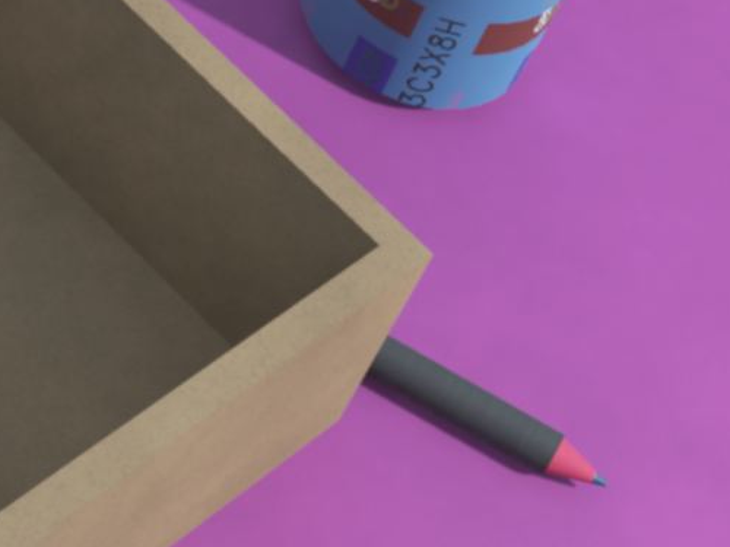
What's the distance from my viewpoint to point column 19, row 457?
65.6 cm
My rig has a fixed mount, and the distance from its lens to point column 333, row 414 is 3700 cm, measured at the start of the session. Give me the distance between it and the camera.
Roughly 69 cm. The 3700 cm figure must have the wrong number or unit.
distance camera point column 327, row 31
76.6 cm
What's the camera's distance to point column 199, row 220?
68.2 cm
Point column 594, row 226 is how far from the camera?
77.2 cm
